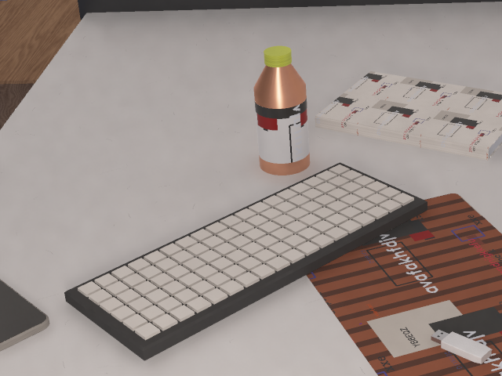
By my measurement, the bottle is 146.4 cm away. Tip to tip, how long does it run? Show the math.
Distance = 146.4 cm (as stated)
Edge pixels: (277, 46), (285, 175)
Span in the image = sqrt((285 - 277)**2 + (175 - 46)**2) = 129 px
Focal length ~ 1120 px
Physical span = distance * span in the image / focal length = 146.4 * 129 / 1120 = 16.9 cm
